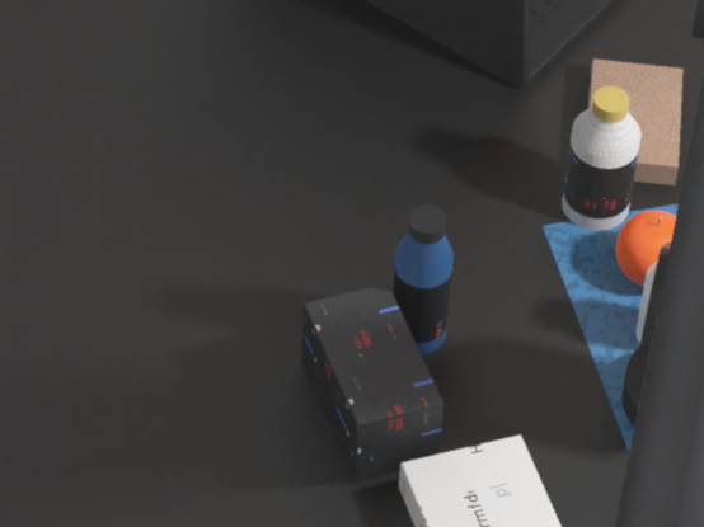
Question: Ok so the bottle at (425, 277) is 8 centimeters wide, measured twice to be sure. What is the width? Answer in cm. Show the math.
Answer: Physical span ≈ 8.0 cm (your figure)
No estimate is needed, so the answer is 8.0 cm.
